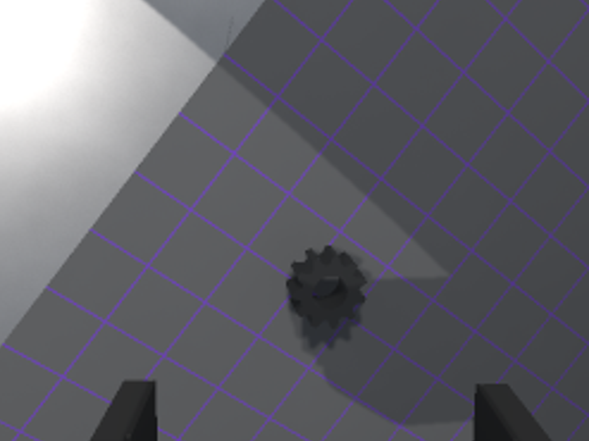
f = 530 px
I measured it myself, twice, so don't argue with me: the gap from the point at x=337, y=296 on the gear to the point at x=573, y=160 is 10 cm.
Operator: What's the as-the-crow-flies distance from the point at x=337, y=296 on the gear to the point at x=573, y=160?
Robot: 10 cm
